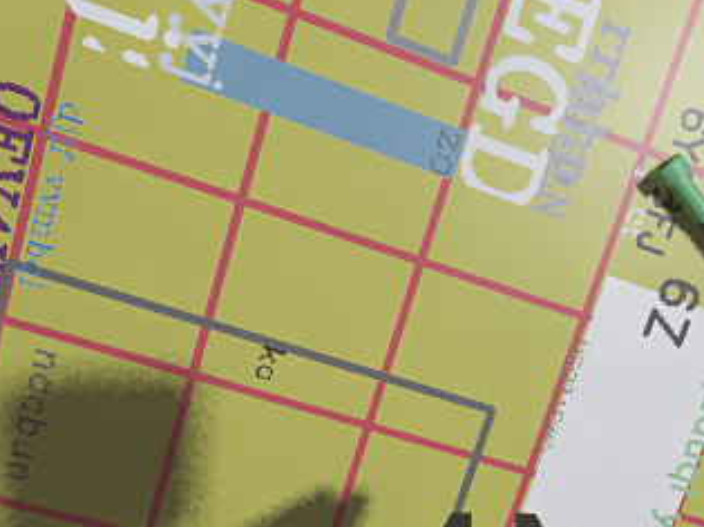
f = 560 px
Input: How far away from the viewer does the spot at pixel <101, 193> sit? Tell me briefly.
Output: Close to 16.3 cm.
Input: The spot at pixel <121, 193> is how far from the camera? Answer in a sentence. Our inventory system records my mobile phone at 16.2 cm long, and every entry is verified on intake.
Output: I'd estimate 16.2 cm.
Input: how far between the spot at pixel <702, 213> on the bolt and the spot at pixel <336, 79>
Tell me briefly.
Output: Around 9.9 cm.
